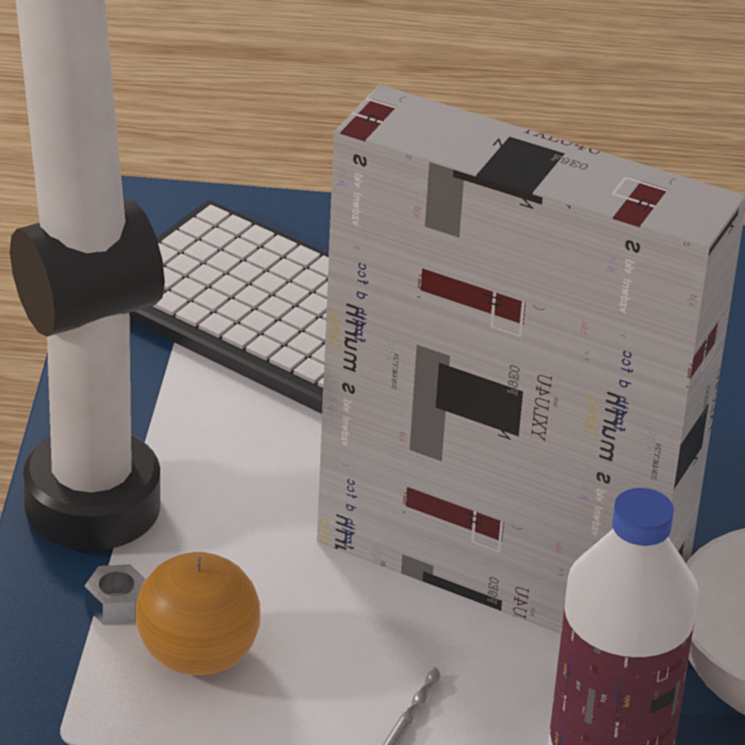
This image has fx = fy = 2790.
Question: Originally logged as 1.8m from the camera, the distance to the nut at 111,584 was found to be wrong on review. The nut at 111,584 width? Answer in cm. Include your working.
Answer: Depth ≈ 160.1 cm
Edges: (85, 594), (138, 594)
Apparent size = 138 - 85 = 53 px
Physical size = depth × apparent size / focal length = 160.1 × 53 / 2790 = 3.0 cm
